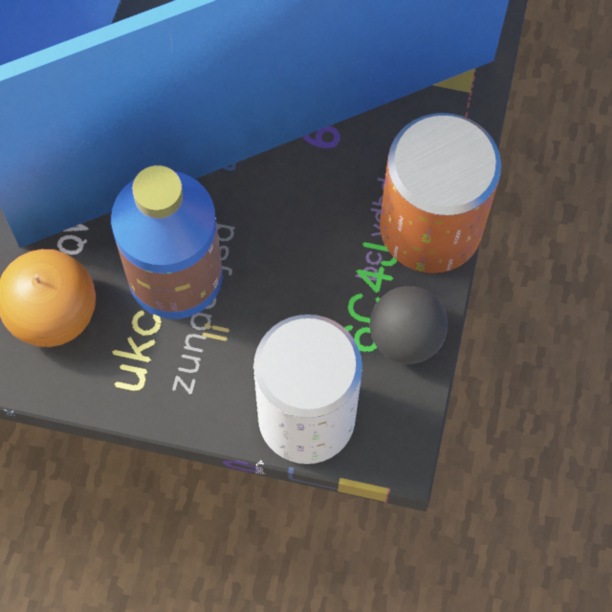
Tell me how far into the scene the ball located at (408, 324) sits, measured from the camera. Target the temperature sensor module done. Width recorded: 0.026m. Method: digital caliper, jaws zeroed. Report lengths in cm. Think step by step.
True size: about 5.2 cm
Endpoints: (370, 325), (447, 325)
Size in pixels = 447 - 370 = 77 px
Focal length: about 1440 px
Distance = focal length * true size / size in pixels = 1440 * 5.2 / 77 = 97.2 cm
